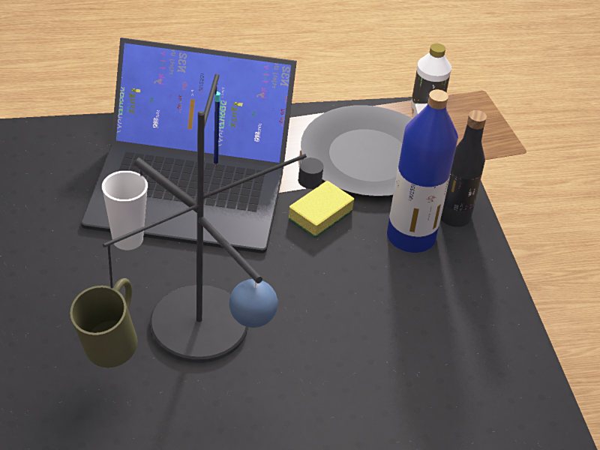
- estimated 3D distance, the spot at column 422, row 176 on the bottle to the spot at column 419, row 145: 0.06 metres
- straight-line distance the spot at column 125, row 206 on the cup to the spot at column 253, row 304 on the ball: 0.25 metres
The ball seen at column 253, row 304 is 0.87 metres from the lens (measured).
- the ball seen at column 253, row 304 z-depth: 0.87 metres
